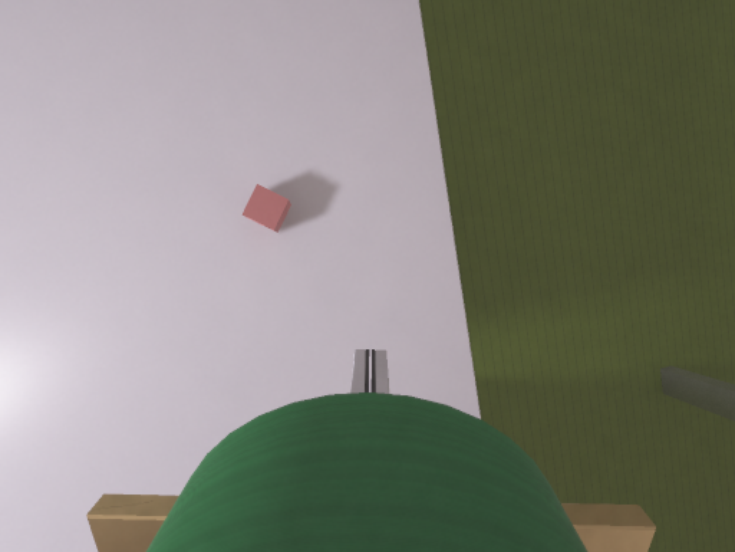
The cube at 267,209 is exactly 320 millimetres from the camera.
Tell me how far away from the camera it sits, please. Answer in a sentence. The depth is 320 millimetres.
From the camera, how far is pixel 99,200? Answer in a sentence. That's 328 millimetres.
